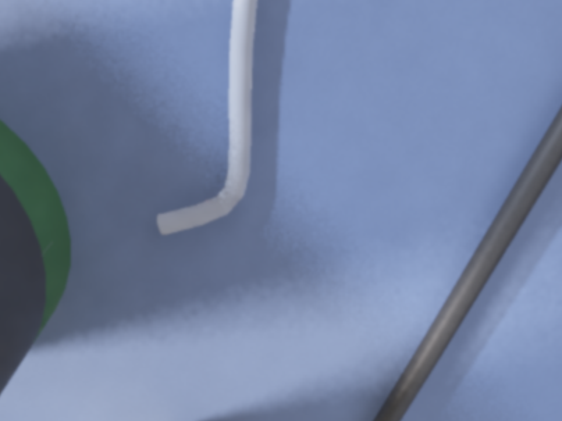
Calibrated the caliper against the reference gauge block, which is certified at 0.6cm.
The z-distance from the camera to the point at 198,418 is 12.5cm.
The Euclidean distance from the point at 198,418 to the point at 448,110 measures 8.1cm.
